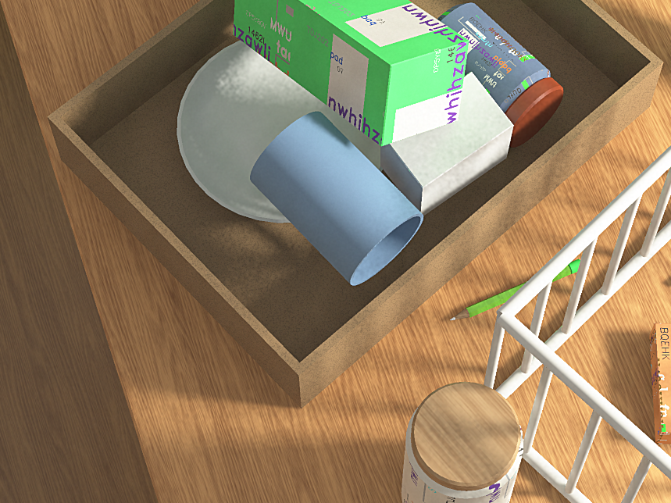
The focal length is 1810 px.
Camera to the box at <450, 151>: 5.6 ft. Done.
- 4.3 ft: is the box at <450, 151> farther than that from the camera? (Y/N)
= Y
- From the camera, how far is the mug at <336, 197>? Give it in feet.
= 5.4
